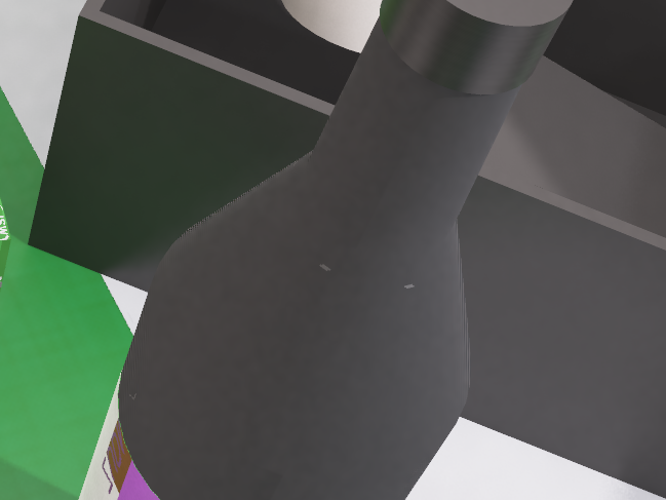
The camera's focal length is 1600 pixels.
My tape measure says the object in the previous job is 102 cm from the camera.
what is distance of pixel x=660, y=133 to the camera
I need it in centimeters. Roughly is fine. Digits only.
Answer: 67
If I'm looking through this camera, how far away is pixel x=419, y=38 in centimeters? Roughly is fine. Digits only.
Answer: 27
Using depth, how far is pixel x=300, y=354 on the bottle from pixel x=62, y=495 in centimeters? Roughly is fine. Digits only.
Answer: 23
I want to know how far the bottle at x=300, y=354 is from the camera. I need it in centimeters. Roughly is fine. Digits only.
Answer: 32
